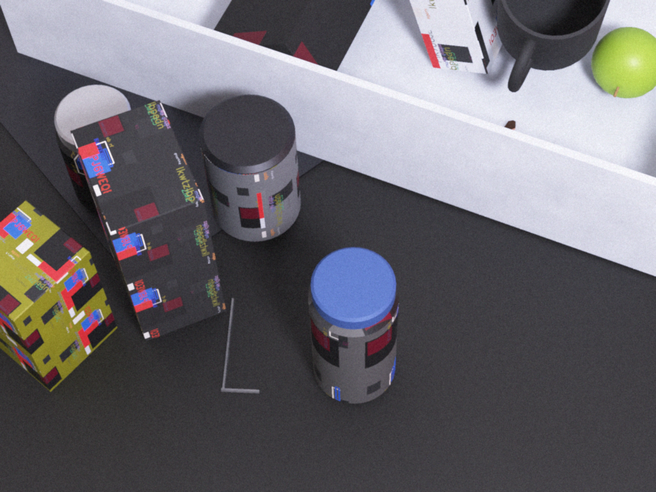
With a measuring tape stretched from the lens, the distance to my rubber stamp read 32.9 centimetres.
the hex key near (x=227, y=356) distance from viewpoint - 101.1 centimetres.
